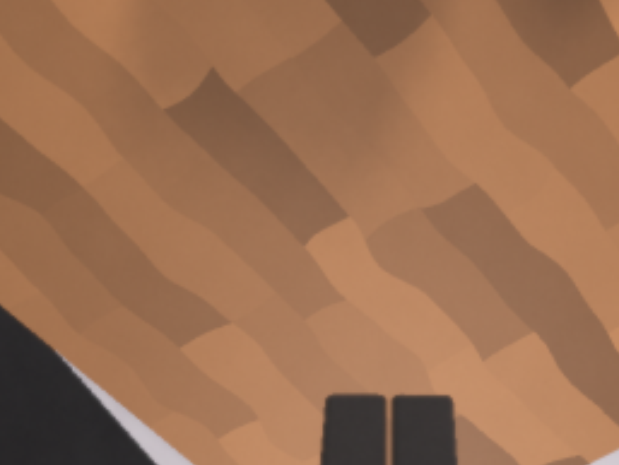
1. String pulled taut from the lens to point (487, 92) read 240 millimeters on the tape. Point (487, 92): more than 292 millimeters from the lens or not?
no
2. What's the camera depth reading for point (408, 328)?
The depth is 282 millimeters.
